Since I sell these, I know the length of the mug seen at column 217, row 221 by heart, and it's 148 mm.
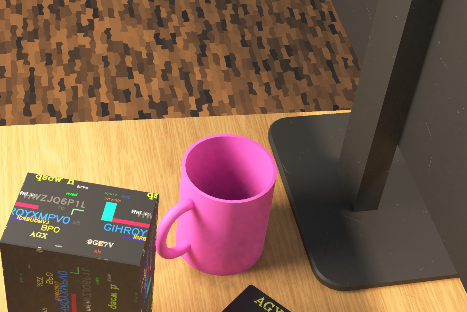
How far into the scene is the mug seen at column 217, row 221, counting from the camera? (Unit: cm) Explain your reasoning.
True size ≈ 14.8 cm (your figure)
Edges: (198, 270), (246, 137)
Size in pixels = √((246 - 198)² + (270 - 137)²) = 141 px
Focal length ≈ 950 px
Depth = focal length · true size / size in pixels = 950 · 14.8 / 141 = 99.7 cm
